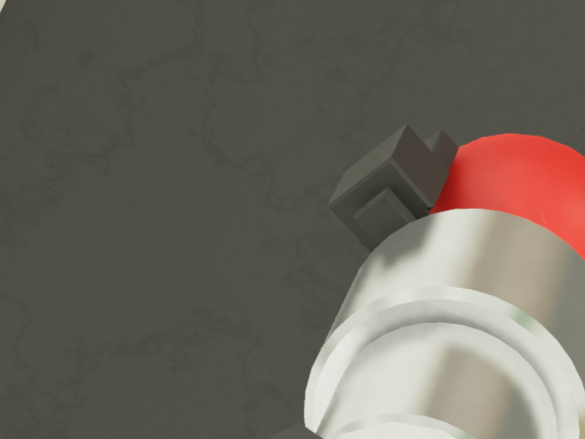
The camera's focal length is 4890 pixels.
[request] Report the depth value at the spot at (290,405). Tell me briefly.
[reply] Looks like 1.68 metres.
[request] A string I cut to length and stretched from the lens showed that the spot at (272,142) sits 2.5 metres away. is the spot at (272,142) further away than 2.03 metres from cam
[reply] yes
